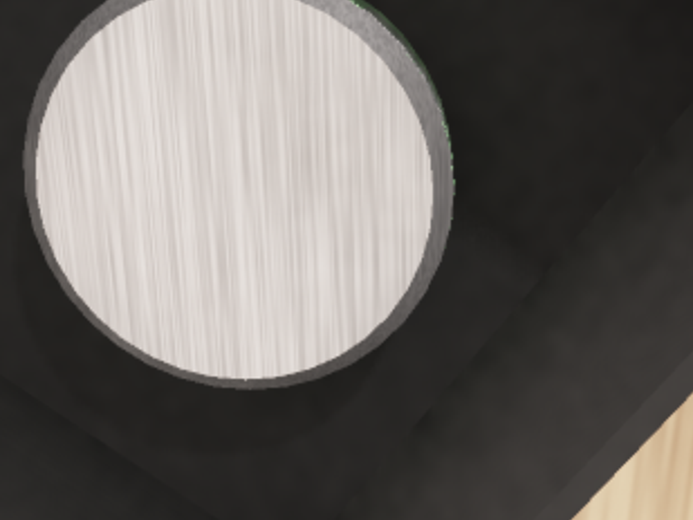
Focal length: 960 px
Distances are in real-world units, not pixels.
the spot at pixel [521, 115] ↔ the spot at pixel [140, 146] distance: 83 millimetres.
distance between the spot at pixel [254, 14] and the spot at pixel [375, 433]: 109 millimetres.
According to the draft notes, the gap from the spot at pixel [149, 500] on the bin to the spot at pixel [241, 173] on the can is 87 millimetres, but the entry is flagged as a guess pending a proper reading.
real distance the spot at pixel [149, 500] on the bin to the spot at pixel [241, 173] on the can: 95 millimetres.
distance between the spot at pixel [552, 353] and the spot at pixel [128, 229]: 86 millimetres.
